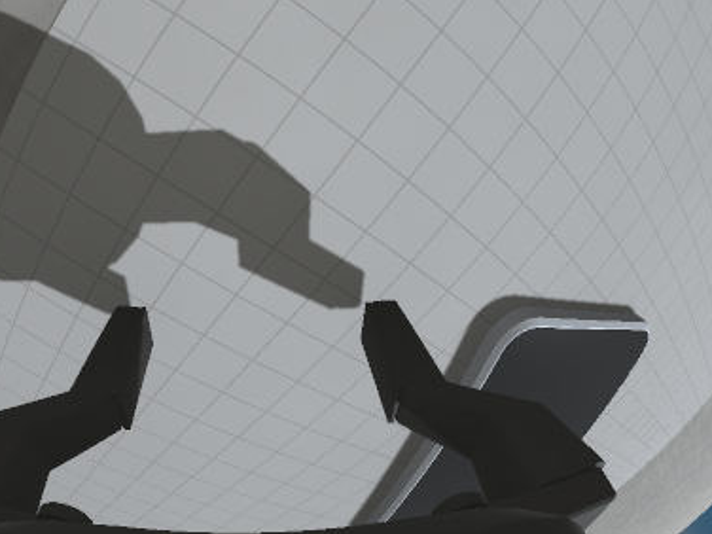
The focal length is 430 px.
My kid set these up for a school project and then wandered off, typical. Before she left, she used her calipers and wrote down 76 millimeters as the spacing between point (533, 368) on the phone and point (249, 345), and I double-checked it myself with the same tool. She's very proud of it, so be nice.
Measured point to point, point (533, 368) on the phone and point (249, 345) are 76 millimeters apart.
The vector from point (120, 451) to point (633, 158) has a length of 165 millimeters.
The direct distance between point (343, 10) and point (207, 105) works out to 30 millimeters.
